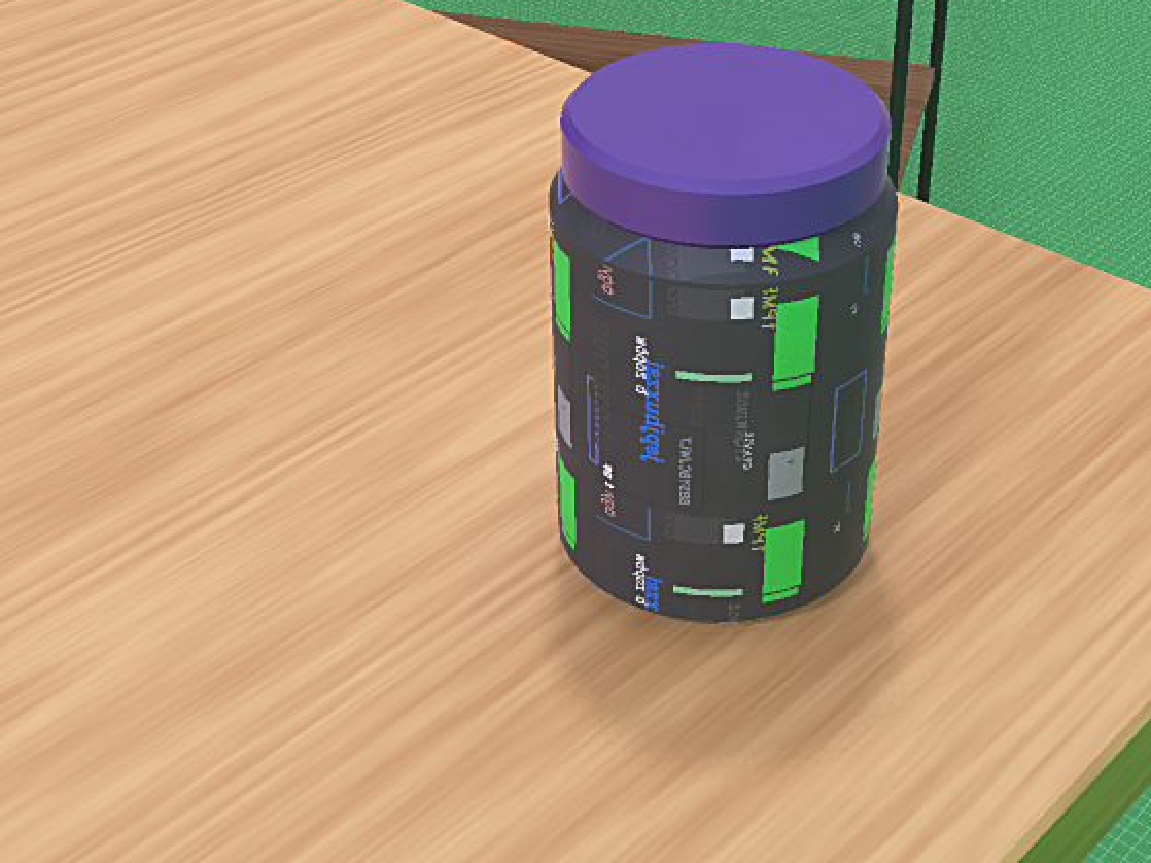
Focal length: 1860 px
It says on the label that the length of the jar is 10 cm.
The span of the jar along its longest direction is 10 cm.
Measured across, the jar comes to 6 cm.
